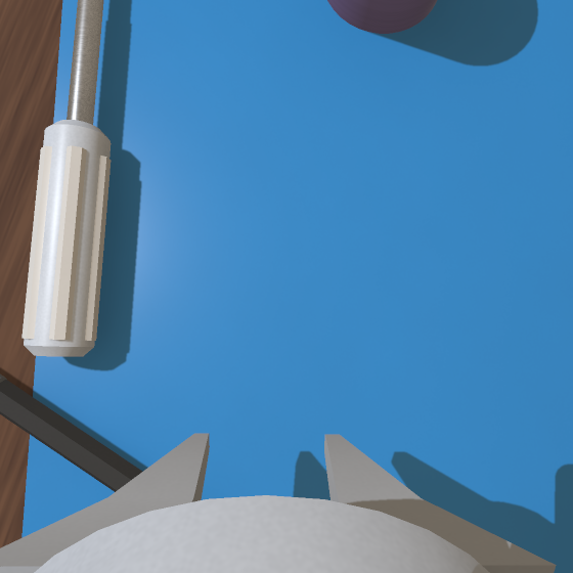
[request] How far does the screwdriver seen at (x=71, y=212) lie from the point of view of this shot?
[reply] 142 mm
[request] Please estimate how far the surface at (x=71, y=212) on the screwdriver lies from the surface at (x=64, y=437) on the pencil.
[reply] 68 mm
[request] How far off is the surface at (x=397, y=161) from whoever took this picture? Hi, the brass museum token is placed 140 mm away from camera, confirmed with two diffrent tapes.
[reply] 169 mm
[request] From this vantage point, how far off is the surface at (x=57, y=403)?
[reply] 156 mm
